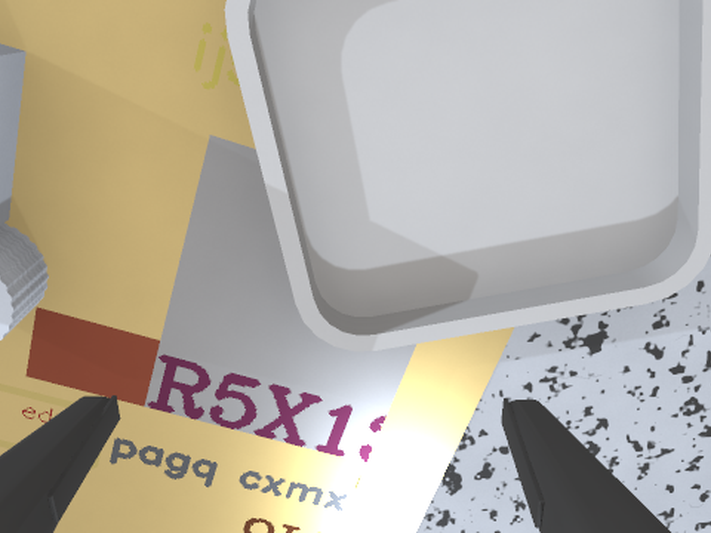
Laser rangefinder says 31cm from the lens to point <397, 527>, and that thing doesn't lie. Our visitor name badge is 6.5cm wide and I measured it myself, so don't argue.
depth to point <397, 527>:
31cm.
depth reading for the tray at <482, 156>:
24cm.
